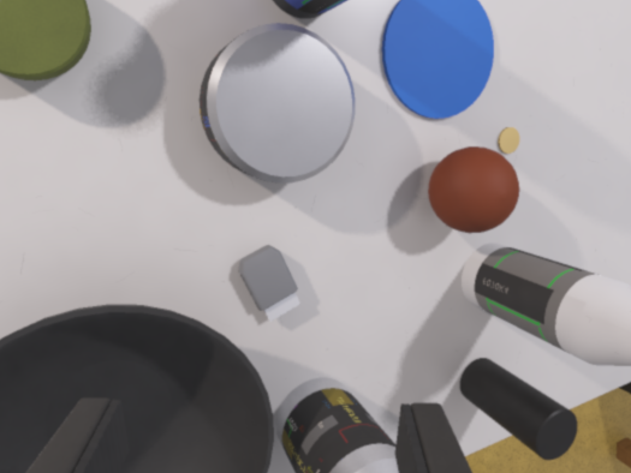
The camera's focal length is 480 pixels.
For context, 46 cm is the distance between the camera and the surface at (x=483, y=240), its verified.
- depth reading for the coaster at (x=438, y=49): 39 cm
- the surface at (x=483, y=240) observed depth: 46 cm
